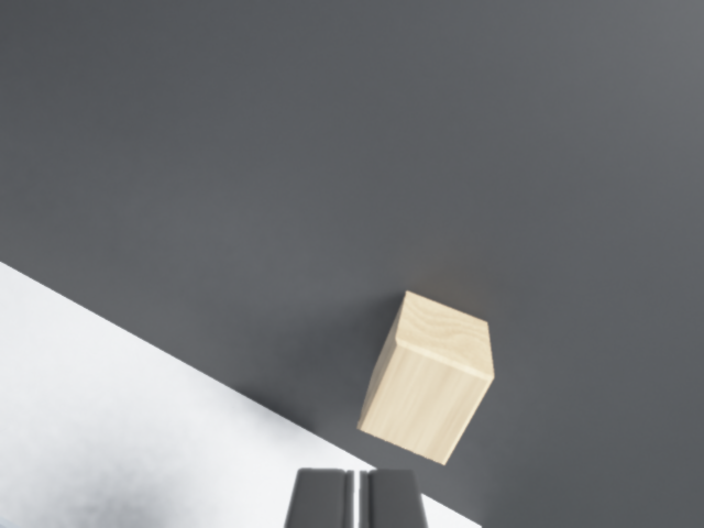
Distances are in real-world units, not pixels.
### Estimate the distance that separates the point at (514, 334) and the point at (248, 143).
110 millimeters

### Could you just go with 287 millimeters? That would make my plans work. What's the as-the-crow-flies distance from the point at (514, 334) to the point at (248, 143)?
110 millimeters

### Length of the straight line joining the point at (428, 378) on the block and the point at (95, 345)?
131 millimeters

